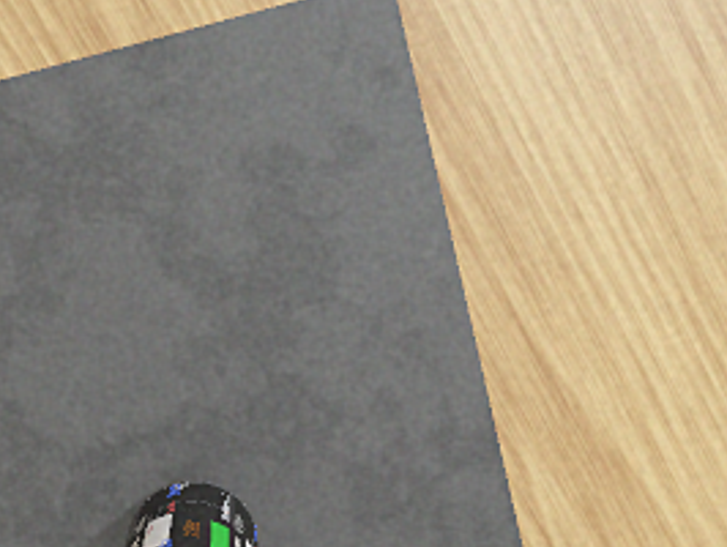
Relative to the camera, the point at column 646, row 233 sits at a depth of 36.4 cm.
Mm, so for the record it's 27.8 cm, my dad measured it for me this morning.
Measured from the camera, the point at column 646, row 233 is 27.8 cm away.
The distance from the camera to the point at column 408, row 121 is 26 cm.
